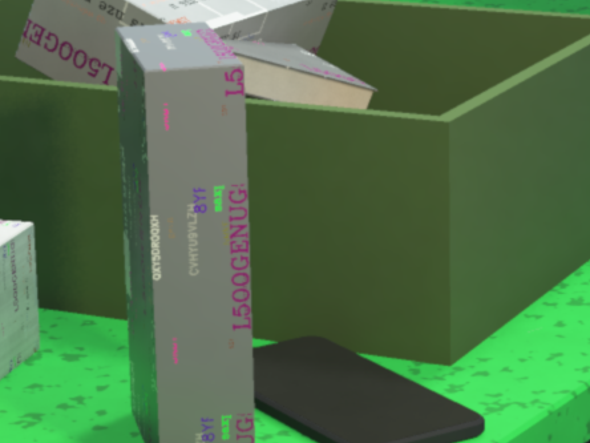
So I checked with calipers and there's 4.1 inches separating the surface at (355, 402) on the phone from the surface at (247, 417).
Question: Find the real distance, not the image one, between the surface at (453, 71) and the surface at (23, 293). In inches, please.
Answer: About 16.4 inches

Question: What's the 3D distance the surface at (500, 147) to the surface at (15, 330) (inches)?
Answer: About 12.2 inches

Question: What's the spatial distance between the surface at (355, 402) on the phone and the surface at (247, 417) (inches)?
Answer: 4.1 inches

